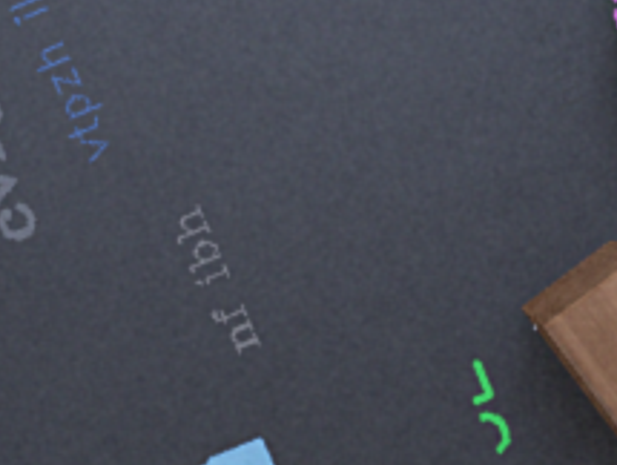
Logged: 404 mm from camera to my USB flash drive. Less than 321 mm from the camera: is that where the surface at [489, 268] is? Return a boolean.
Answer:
True
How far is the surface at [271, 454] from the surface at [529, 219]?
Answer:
Roughly 104 mm
